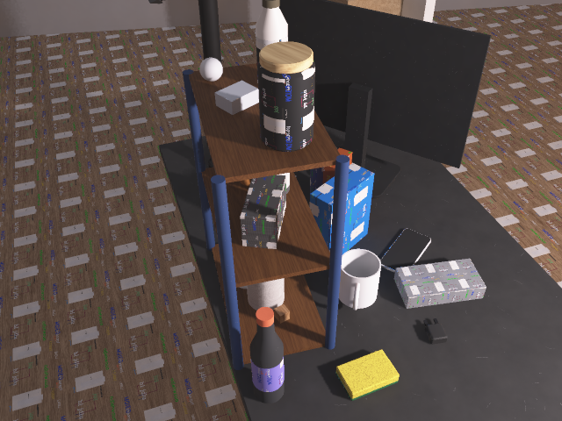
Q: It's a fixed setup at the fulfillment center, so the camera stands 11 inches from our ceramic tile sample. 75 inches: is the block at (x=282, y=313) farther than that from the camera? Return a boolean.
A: false
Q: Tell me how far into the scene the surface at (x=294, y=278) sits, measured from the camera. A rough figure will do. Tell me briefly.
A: Roughly 51 inches.
